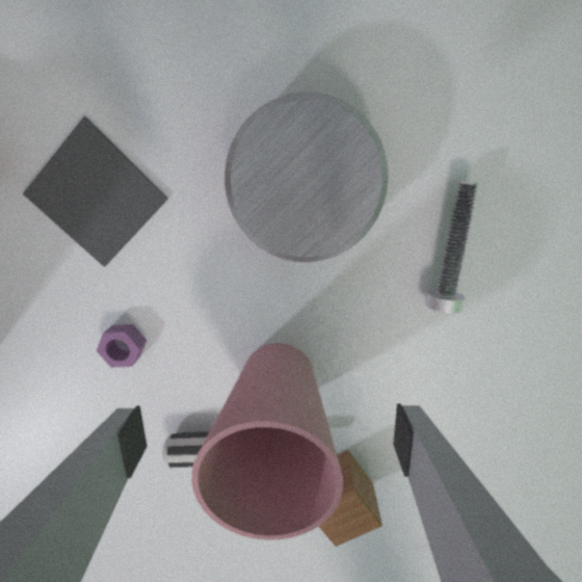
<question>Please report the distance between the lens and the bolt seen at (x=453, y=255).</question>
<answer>Depth: 22 centimetres.</answer>
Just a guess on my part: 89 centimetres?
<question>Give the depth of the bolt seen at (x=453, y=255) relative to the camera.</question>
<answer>I'd say 22 centimetres.</answer>
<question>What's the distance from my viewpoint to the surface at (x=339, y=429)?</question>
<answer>Its depth is about 28.1 centimetres.</answer>
